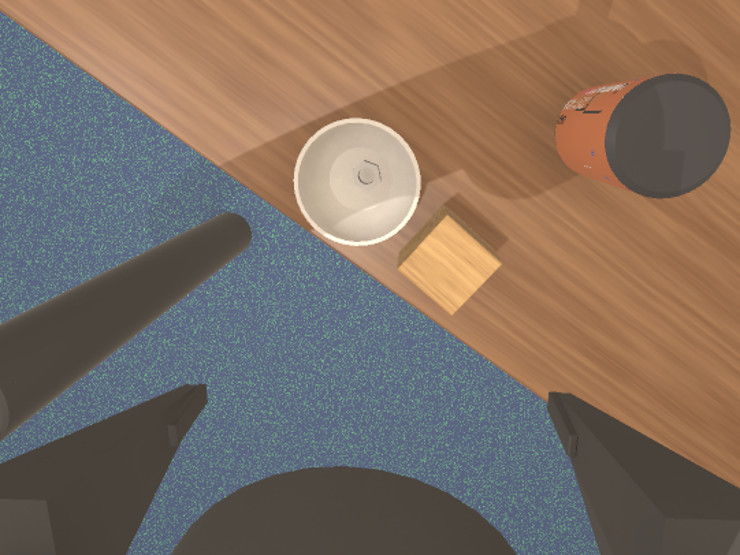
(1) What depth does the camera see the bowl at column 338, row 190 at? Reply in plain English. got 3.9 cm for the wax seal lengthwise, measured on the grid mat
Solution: I'd say 43.4 cm.
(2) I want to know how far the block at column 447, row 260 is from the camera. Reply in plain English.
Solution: I'd estimate 39.4 cm.
